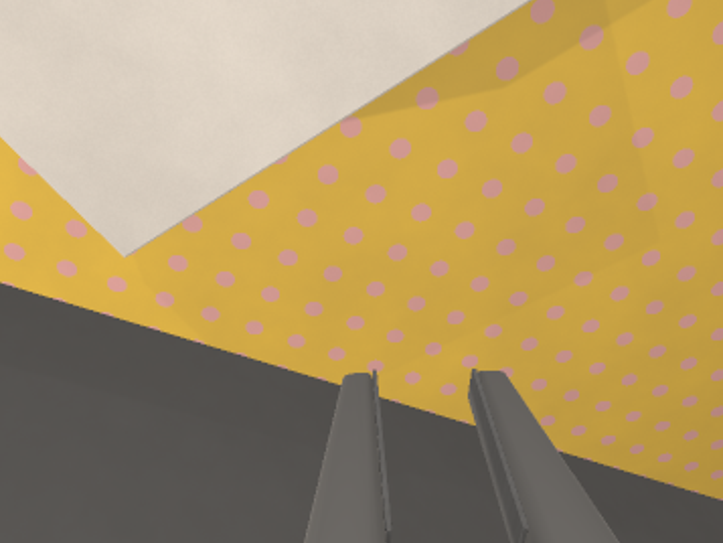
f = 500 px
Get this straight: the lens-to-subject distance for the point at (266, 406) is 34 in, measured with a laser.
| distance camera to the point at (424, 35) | 7 in |
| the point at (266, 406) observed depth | 34 in |
